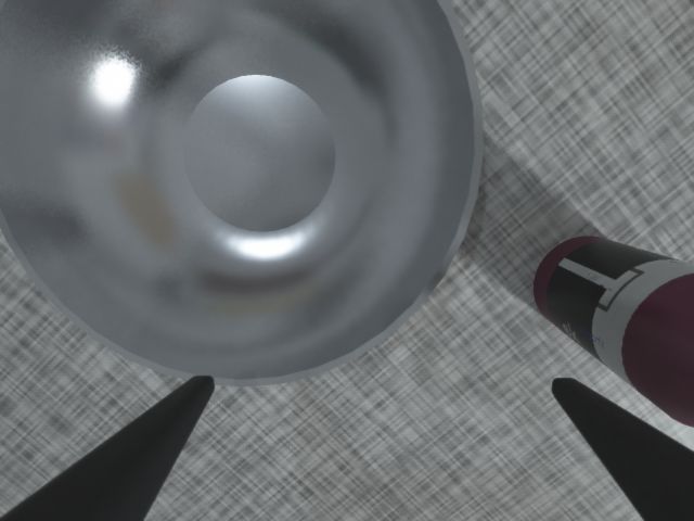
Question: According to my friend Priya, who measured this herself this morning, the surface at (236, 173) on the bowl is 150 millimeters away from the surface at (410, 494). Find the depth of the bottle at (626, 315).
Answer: That's 113 millimeters.

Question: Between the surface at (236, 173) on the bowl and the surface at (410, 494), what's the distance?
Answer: 150 millimeters

